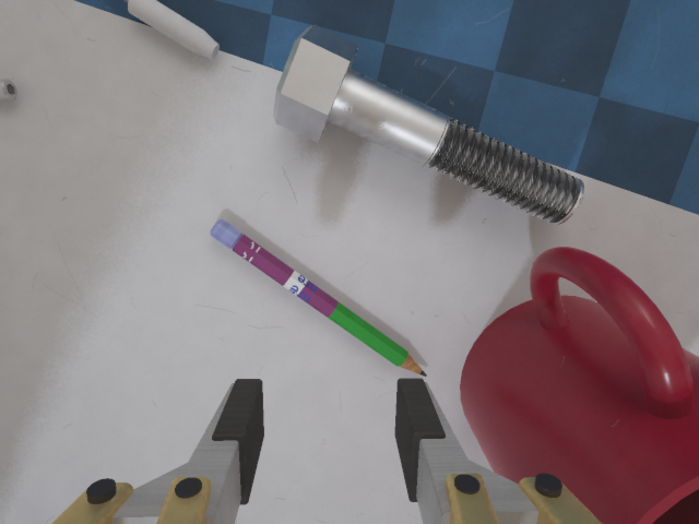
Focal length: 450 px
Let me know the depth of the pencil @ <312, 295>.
184 mm.
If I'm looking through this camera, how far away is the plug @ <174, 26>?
159 mm.
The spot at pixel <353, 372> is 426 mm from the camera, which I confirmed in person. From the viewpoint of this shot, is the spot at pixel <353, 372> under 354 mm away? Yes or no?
No.
